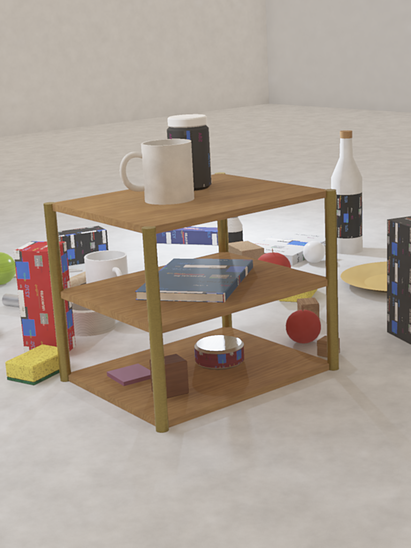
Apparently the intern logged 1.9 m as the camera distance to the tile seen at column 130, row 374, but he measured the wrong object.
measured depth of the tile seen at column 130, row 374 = 1.6 m
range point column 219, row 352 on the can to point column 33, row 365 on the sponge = 0.3 m
